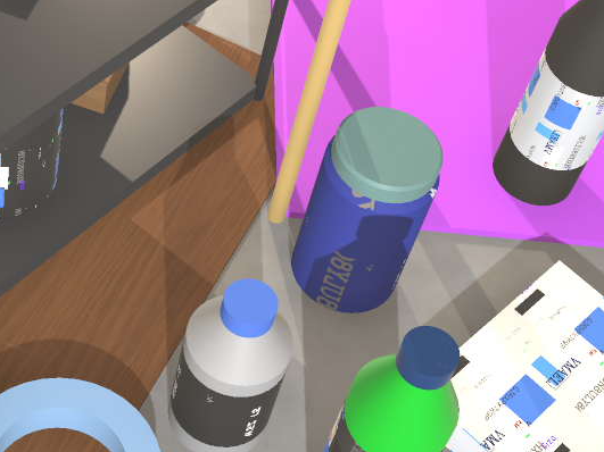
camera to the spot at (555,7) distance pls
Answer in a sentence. Measured from the camera, the spot at (555,7) is 112.4 centimetres away.
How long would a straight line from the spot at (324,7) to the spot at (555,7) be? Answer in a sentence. A straight line from the spot at (324,7) to the spot at (555,7) would be 19.4 centimetres long.
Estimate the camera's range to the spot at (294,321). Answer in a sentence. The depth of the spot at (294,321) is 89.5 centimetres.
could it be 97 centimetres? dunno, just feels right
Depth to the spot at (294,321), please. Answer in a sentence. The distance between the lens and the spot at (294,321) is 89.5 centimetres.
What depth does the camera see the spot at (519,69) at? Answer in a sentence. The spot at (519,69) has a depth from the camera of 107.1 centimetres.
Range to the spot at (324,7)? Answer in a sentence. The camera depth at the spot at (324,7) is 107.2 centimetres.
